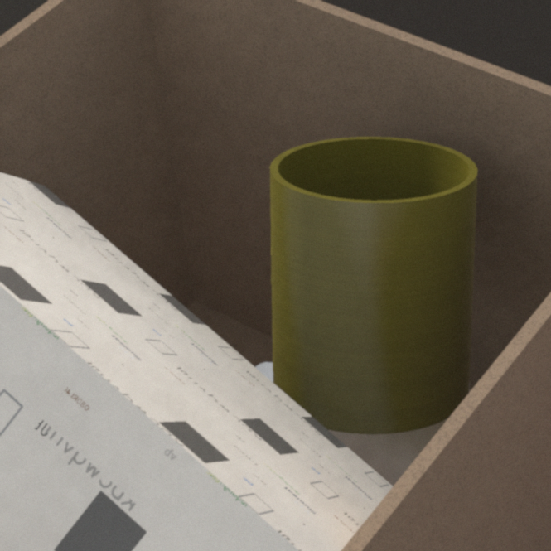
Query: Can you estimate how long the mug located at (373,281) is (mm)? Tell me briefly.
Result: The span of the mug located at (373,281) along its longest direction is 120 mm.
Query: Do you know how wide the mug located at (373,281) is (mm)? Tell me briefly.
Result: Measured across, the mug located at (373,281) comes to 76 mm.
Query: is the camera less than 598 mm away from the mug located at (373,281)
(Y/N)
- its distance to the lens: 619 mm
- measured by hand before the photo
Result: N
